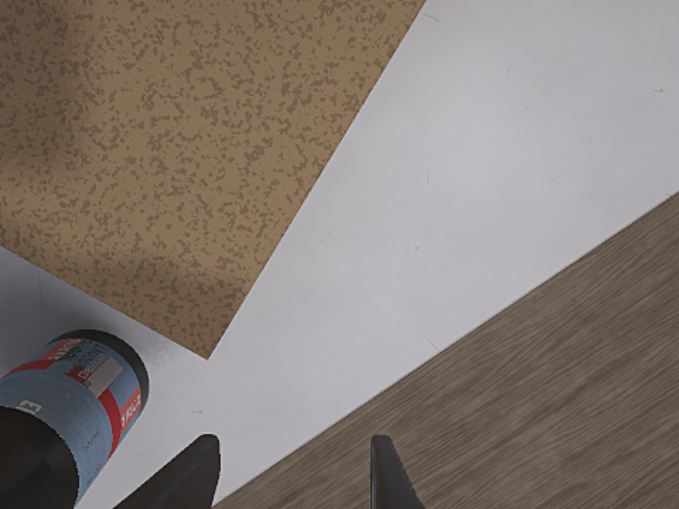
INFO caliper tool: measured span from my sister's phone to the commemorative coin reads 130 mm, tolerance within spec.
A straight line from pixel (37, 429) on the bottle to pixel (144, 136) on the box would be 126 mm long.
